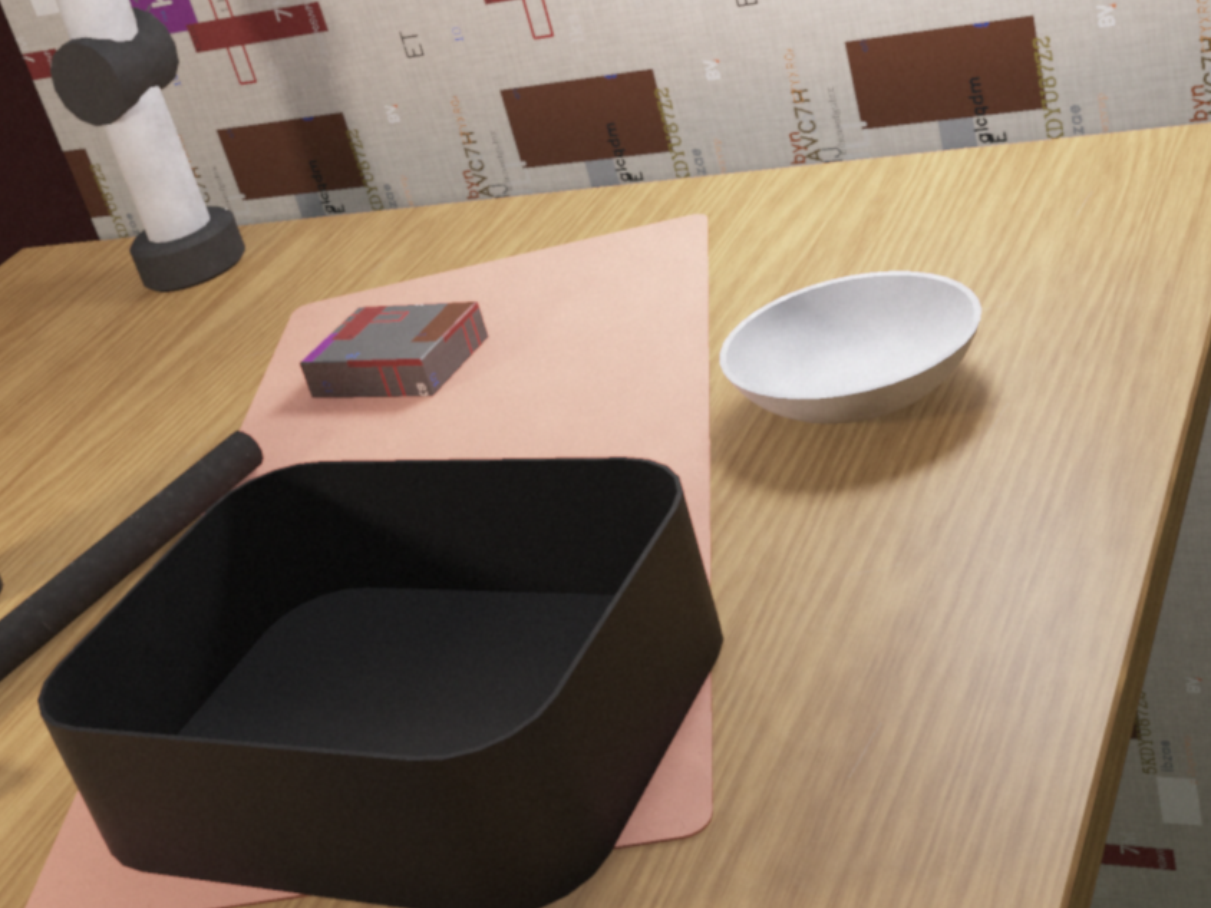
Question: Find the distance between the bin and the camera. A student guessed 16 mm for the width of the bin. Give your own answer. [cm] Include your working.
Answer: Real size ≈ 27.3 cm
Opposite edges: (39, 693), (702, 684)
Size in the image = √((702 − 39)² + (693 − 684)²) = 663 px
Focal length ≈ 1830 px
Distance from the camera = focal length × real size ÷ size in the image = 1830 × 27.3 ÷ 663 = 75.4 cm
